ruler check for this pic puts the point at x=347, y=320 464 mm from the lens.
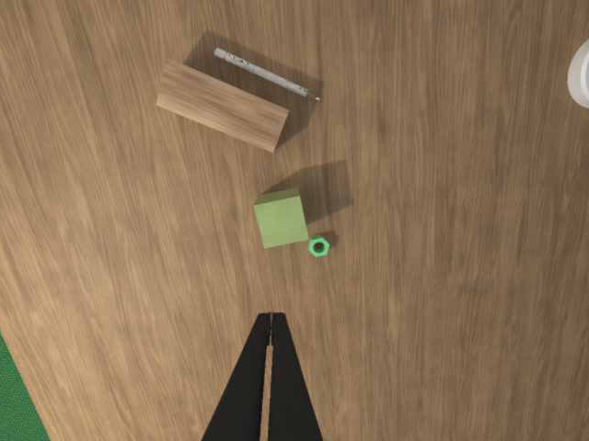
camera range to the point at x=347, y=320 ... 464 mm.
